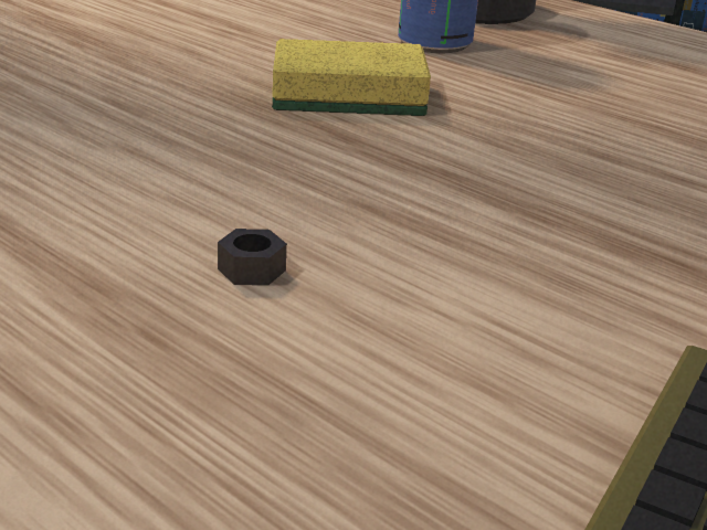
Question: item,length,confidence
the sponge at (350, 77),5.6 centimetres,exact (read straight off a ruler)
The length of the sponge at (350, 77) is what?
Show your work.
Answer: True span = 5.6 cm (given)
Answer: 5.6 cm
